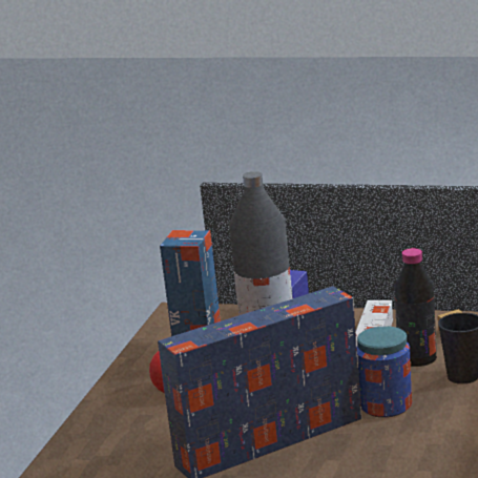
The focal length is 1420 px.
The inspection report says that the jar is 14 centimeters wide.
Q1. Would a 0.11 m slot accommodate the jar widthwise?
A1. No.

